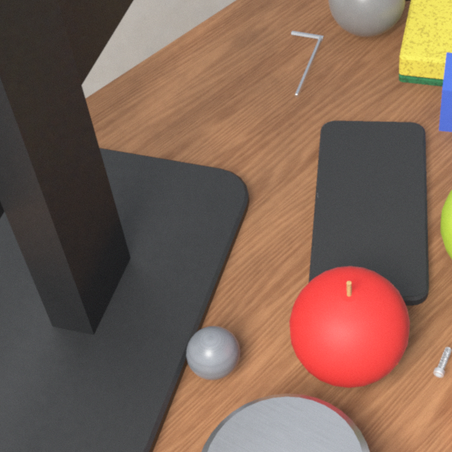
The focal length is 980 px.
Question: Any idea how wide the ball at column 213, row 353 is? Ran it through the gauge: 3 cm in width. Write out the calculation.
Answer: Physical span = 3.0 cm (given)
There's nothing to calculate: the width is 3.0 cm.
